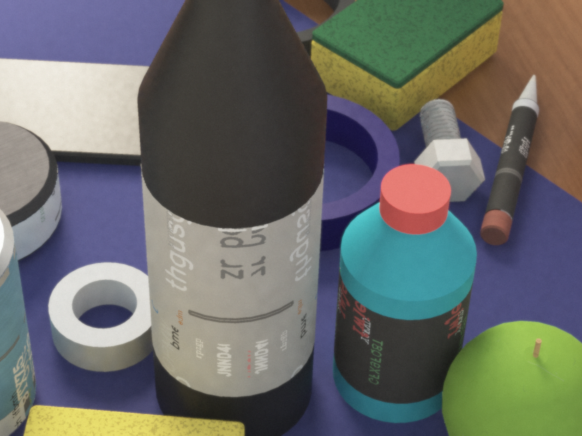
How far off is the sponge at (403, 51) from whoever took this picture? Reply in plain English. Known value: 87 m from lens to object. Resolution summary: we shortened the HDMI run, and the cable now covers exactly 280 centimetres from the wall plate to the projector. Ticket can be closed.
About 87.4 centimetres, going by the photo. Is 87 m a typo?
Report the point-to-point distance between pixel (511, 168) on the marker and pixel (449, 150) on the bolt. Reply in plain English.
Looks like 3.9 centimetres.
